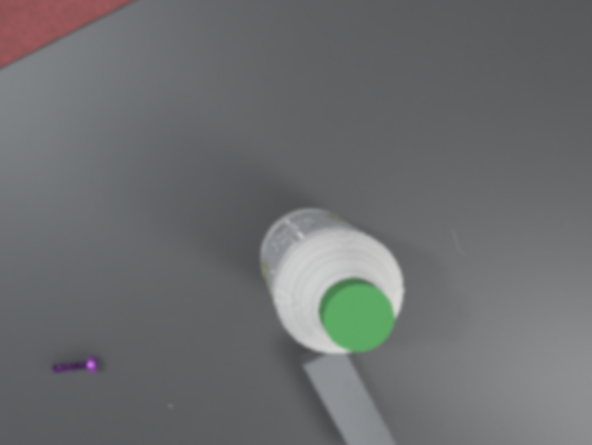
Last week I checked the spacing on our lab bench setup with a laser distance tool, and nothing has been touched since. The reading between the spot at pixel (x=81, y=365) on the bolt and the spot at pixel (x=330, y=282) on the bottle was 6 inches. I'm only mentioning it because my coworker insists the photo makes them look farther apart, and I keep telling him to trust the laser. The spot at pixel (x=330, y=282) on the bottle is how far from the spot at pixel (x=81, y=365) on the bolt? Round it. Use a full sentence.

The straight-line distance between the spot at pixel (x=81, y=365) on the bolt and the spot at pixel (x=330, y=282) on the bottle is 6 inches.

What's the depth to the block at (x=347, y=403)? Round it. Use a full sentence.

The block at (x=347, y=403) has a depth from the camera of 12 inches.

